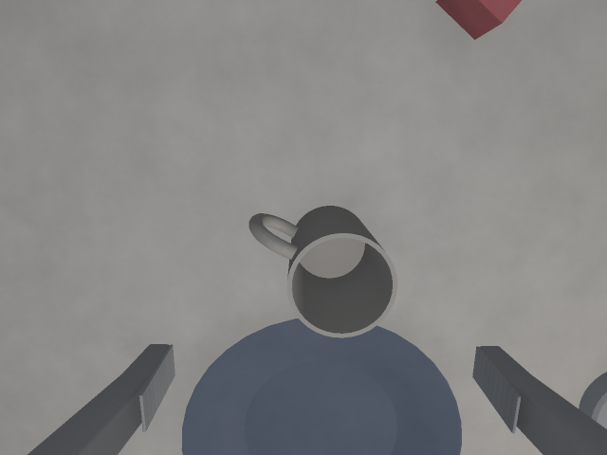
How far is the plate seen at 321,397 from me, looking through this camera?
I'd say 37.7 cm.
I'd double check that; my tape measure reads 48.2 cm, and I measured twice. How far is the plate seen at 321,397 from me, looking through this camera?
48.2 cm, as you mentioned.
